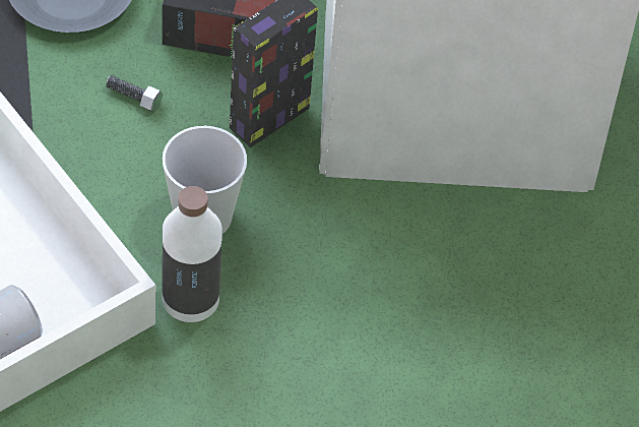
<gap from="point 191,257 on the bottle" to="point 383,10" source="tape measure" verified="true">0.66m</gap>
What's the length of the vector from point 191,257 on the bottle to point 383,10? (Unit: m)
I'll go with the given 0.66m.
